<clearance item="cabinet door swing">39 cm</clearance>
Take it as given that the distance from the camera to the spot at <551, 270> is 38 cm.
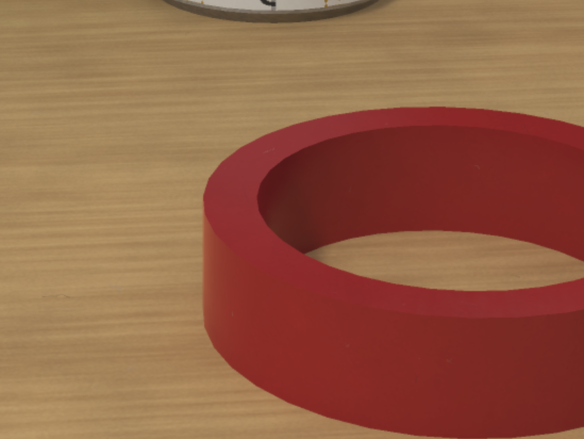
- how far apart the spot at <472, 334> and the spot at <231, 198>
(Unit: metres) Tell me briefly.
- Straight line: 0.055 m.
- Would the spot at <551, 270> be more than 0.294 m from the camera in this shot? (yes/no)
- Yes
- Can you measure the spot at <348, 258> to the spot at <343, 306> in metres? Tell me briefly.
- Straight line: 0.061 m.
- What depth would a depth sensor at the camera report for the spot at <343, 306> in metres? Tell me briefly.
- The camera is 0.322 m from the spot at <343, 306>.
